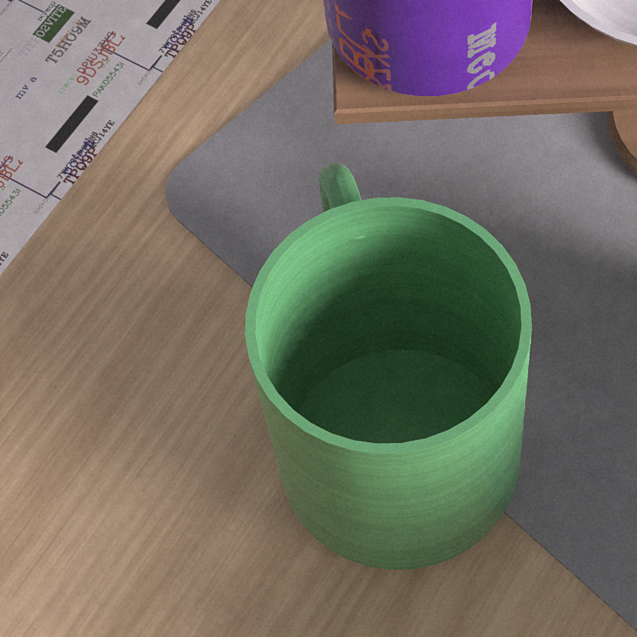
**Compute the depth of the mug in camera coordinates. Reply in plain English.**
57.7cm from the camera.

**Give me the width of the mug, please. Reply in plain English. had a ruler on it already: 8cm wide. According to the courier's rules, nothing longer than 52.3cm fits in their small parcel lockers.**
8cm

